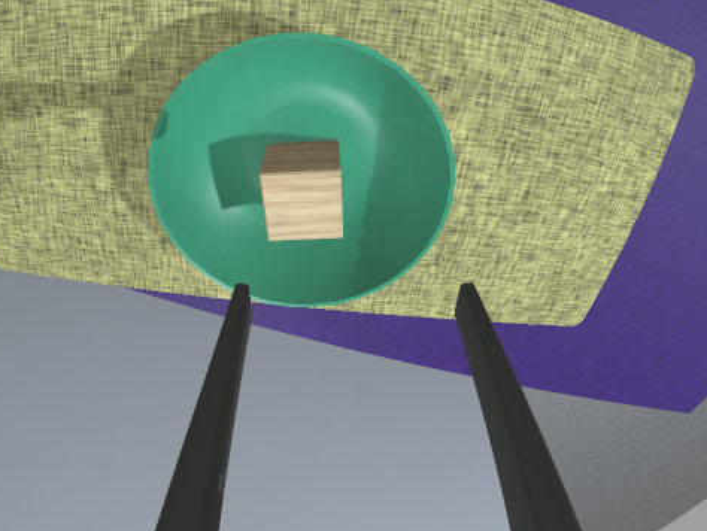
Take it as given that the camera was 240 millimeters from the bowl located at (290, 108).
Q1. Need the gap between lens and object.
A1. Relative to the camera, the bowl located at (290, 108) sits at a depth of 240 millimeters.

